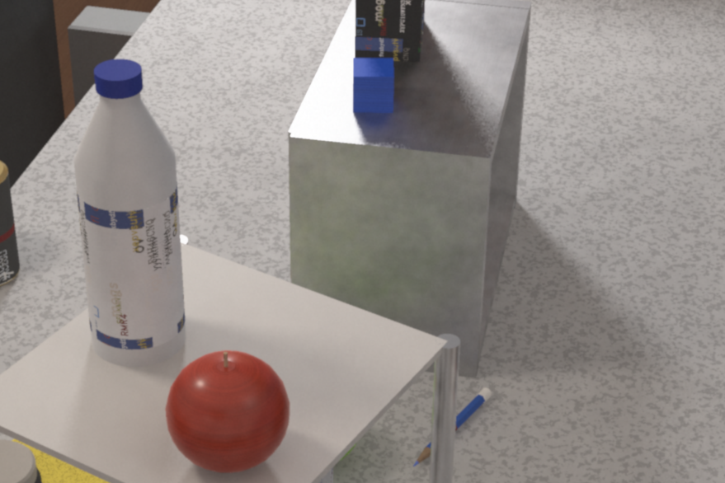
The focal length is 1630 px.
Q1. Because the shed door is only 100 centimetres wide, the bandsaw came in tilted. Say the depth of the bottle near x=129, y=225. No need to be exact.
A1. 106 centimetres.

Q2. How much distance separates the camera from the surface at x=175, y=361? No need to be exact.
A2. 112 centimetres.

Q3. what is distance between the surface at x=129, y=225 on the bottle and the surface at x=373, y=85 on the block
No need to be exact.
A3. 44 centimetres.

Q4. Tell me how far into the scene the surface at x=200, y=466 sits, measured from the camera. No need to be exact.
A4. 103 centimetres.

